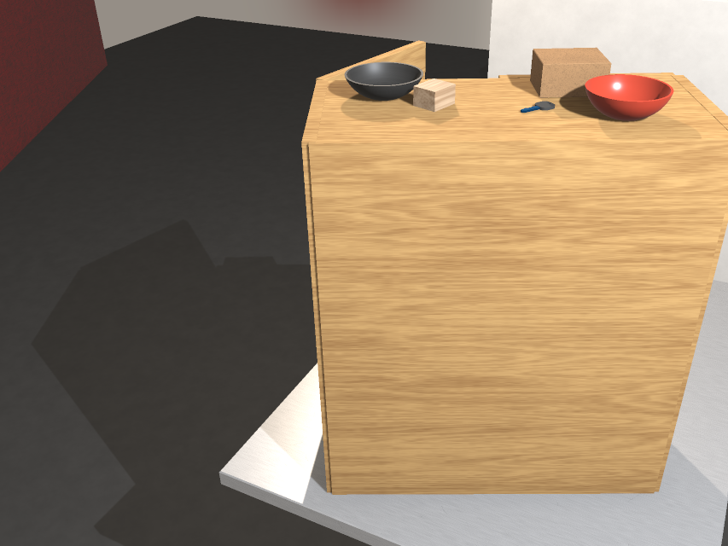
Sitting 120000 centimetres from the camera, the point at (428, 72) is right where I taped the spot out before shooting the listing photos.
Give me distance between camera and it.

That 120000 centimetres doesn't fit this picture. I'd estimate 562.7 centimetres.

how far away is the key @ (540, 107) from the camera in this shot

93.1 centimetres

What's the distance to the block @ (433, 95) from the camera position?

92.4 centimetres

